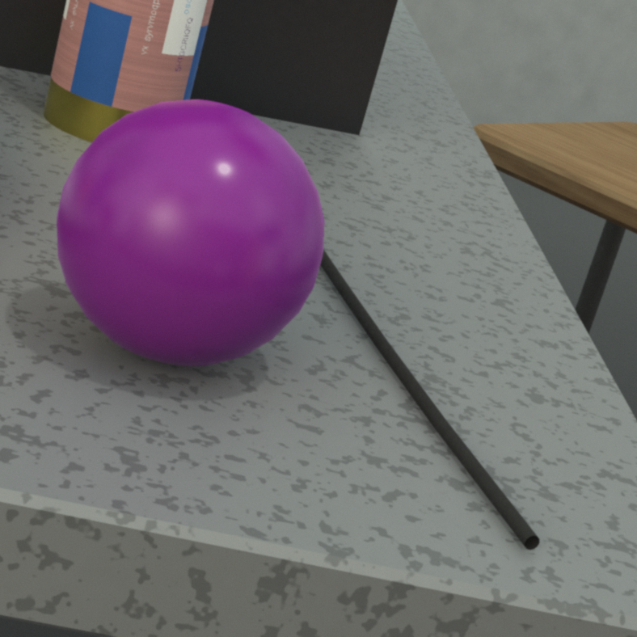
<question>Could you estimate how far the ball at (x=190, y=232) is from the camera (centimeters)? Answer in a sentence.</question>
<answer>The ball at (x=190, y=232) sits 34.1cm from the camera.</answer>
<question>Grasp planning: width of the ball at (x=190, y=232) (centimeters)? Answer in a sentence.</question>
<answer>The width across the ball at (x=190, y=232) works out to 6.4cm.</answer>
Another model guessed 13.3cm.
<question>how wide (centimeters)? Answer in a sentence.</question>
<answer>Measured across, the ball at (x=190, y=232) comes to 6.4cm.</answer>
